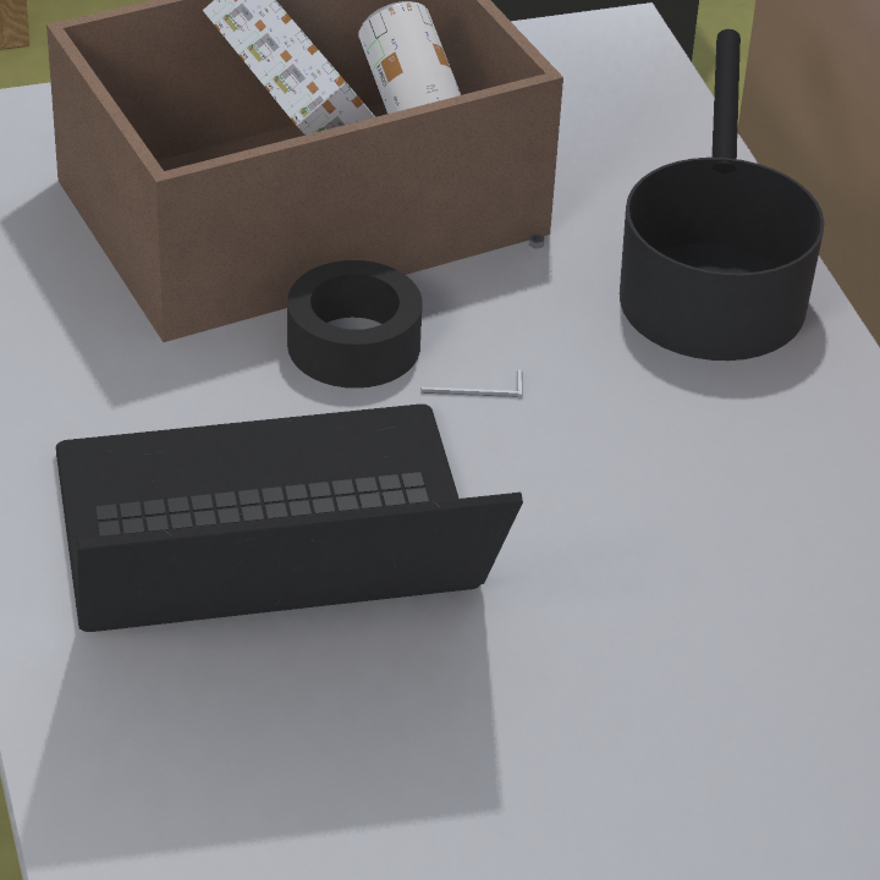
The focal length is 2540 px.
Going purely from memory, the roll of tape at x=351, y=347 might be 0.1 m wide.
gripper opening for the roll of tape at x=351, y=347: 0.11 m.
